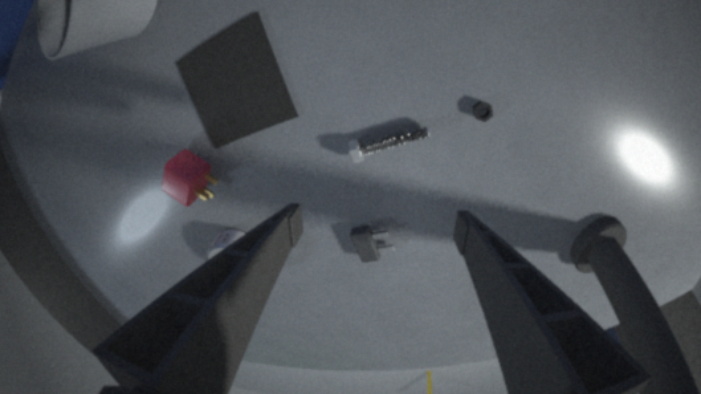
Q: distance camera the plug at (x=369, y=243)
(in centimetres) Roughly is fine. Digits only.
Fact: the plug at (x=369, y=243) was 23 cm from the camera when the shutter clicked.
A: 23
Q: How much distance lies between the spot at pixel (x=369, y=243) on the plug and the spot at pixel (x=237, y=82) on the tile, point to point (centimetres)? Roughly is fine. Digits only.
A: 16
